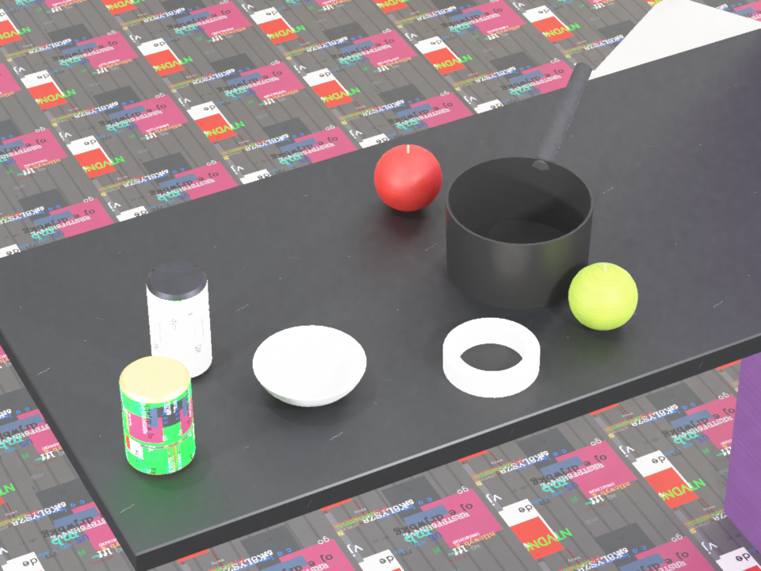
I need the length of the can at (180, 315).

11 cm

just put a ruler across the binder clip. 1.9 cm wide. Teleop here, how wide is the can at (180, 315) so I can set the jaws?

6 cm

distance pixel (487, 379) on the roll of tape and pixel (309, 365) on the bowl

20 cm

